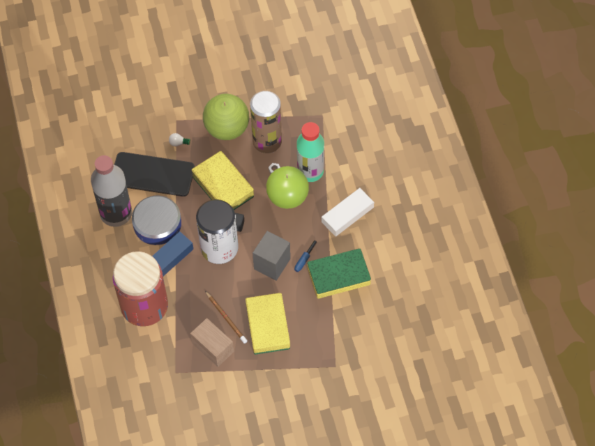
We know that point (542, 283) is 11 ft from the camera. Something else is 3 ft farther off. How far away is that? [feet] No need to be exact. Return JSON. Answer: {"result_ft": 14}
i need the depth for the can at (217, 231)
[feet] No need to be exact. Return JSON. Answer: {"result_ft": 8}
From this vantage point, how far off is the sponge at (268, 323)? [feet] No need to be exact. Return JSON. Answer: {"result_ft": 8}
